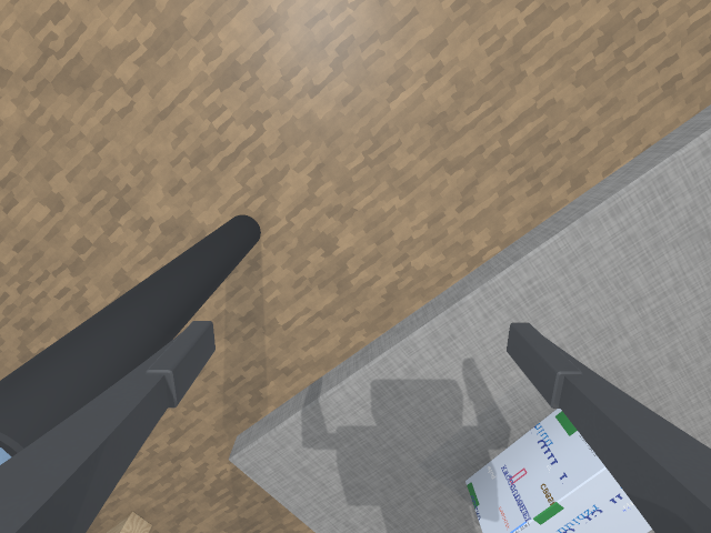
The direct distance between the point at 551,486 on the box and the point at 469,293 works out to 145 mm.
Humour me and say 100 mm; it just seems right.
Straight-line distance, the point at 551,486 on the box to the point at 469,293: 145 mm.
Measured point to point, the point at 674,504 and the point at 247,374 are 1187 mm apart.
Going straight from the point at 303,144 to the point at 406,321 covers 746 mm.
